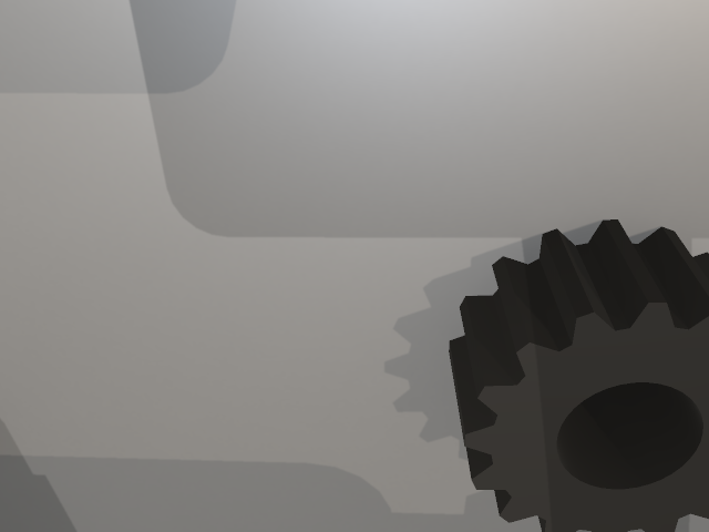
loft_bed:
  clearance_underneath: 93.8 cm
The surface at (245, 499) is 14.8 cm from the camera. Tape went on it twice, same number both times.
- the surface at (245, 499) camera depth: 14.8 cm
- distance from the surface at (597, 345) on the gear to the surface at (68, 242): 7.6 cm
